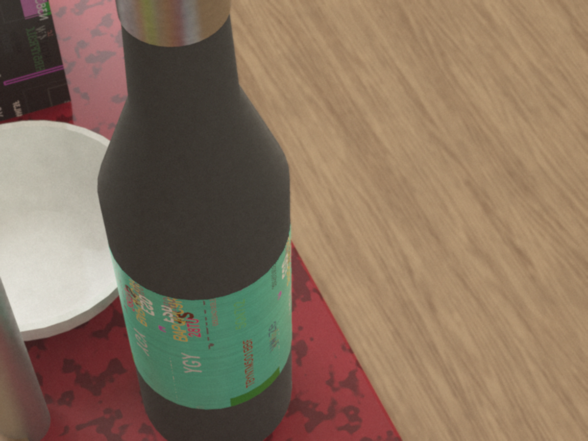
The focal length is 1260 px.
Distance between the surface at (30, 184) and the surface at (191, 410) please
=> 14.7 centimeters
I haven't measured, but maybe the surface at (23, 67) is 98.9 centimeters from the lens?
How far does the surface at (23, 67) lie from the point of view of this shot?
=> 56.3 centimeters
